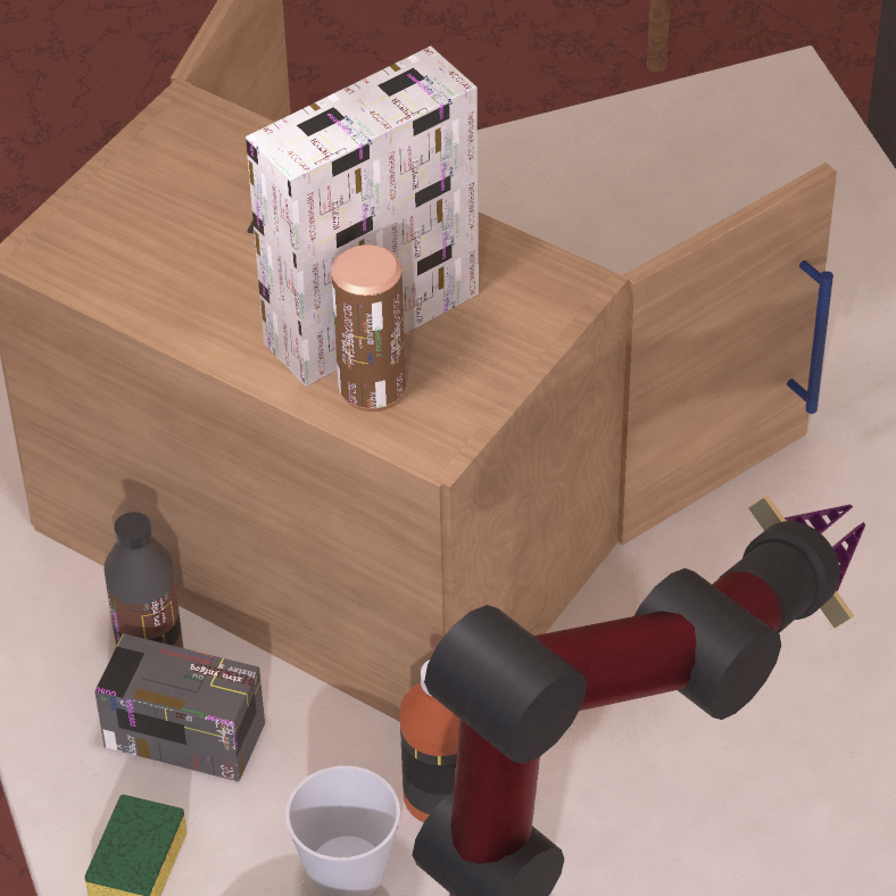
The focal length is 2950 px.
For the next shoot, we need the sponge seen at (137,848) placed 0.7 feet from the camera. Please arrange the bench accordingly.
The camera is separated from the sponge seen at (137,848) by 7.8 feet.
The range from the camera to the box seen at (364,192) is 7.2 feet.
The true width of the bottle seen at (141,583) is 0.2 feet.
